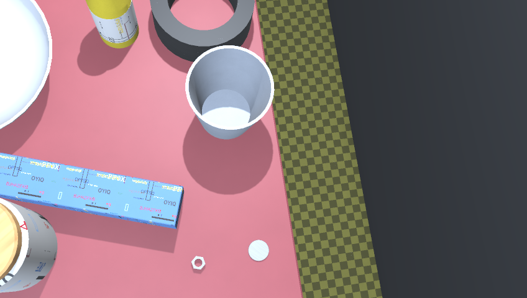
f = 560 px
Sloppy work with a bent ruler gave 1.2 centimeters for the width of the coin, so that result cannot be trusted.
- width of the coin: 2.2 centimeters
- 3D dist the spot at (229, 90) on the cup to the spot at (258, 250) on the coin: 18.1 centimeters
